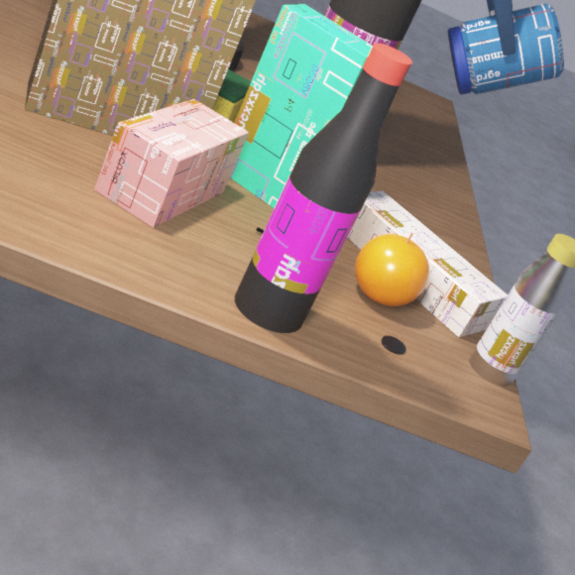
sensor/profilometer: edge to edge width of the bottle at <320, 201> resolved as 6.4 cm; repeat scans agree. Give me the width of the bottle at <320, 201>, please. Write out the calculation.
Physical size ≈ 6.4 cm (from the question)
Answer: 6.4 cm
